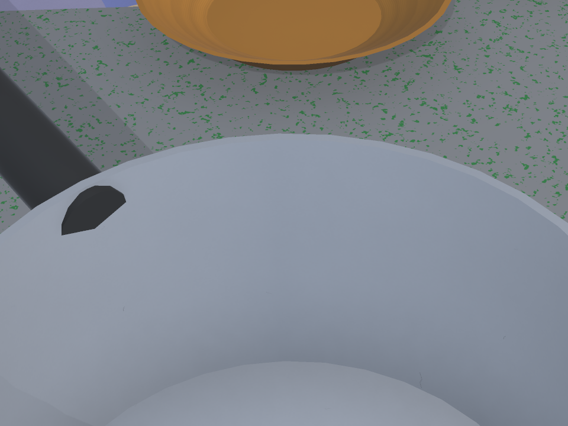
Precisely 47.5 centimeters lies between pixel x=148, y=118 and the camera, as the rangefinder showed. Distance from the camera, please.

The stated value is 47.5 centimeters.

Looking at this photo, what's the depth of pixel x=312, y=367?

That's 35.4 centimeters.

